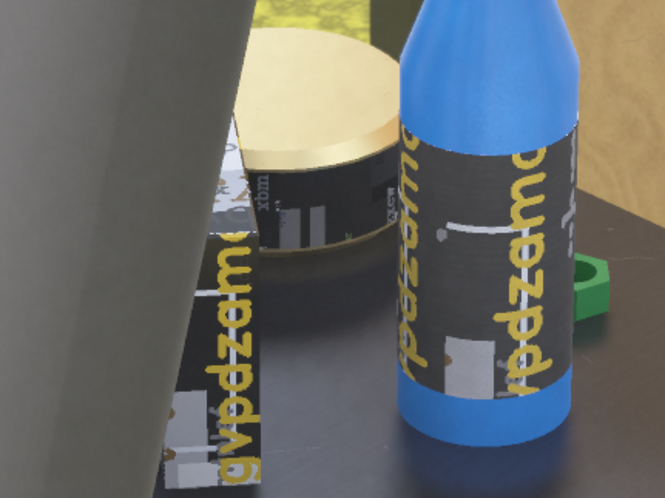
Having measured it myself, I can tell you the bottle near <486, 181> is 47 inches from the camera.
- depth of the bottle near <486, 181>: 47 inches
